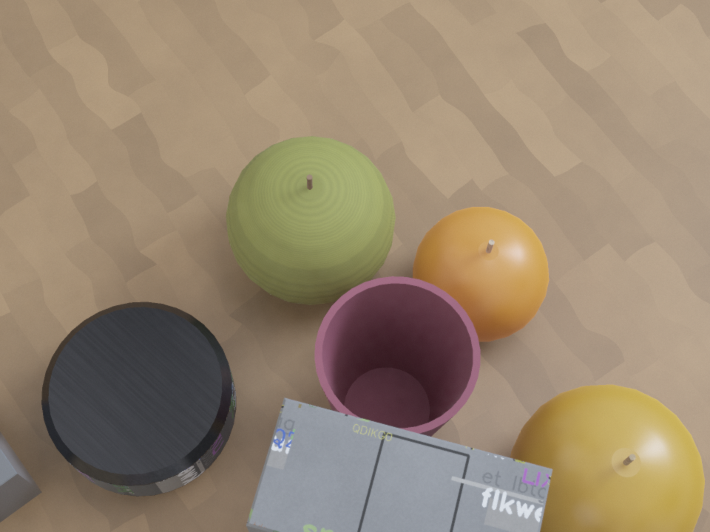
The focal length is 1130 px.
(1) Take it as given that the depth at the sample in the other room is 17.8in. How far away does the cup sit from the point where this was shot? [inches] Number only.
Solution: 20.7
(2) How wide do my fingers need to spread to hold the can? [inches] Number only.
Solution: 3.4
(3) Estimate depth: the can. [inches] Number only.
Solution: 19.7
